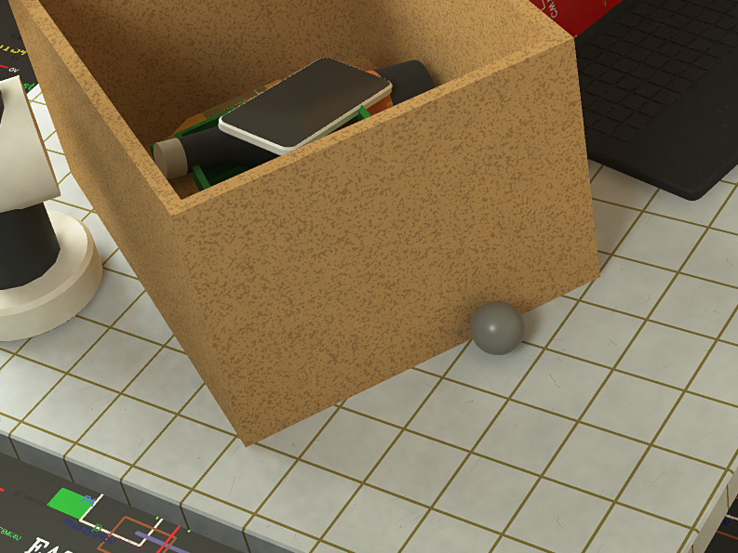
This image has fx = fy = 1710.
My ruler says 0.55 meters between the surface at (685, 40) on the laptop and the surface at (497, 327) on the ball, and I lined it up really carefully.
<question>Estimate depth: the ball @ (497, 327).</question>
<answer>1.71 meters</answer>
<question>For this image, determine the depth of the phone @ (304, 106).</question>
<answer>1.83 meters</answer>
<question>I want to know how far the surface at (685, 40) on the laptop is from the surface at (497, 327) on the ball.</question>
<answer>0.55 meters</answer>
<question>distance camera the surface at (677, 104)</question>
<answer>1.97 meters</answer>
